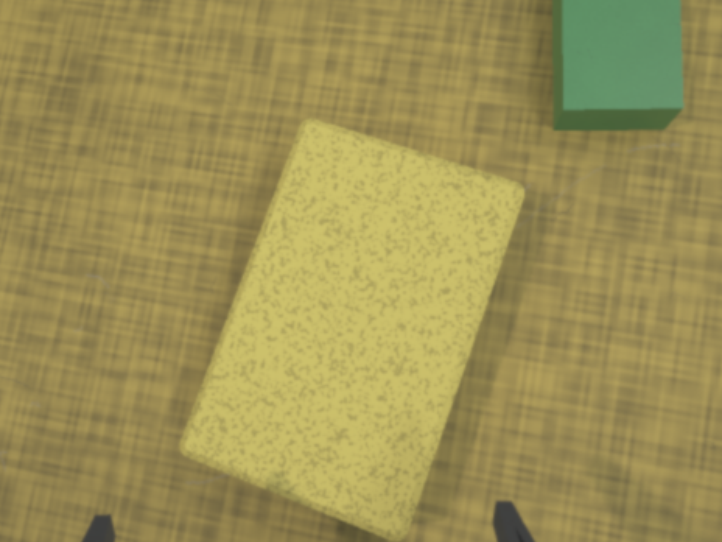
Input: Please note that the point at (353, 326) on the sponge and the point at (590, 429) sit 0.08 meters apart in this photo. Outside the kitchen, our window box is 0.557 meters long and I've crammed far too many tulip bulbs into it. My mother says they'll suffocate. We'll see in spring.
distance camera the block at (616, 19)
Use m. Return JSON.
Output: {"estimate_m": 0.243}
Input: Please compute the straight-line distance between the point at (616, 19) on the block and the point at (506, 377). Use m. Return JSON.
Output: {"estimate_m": 0.112}
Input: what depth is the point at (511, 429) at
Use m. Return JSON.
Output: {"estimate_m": 0.245}
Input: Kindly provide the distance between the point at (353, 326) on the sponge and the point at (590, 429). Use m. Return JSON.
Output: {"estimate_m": 0.08}
